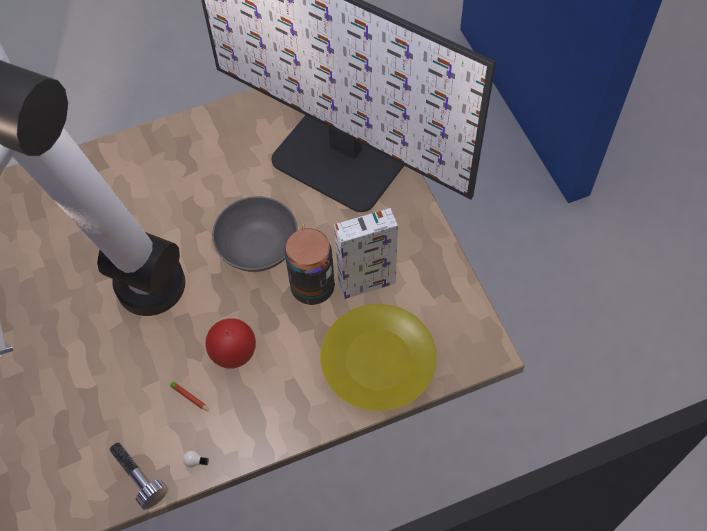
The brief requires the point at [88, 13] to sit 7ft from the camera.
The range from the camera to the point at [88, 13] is 10.1ft.
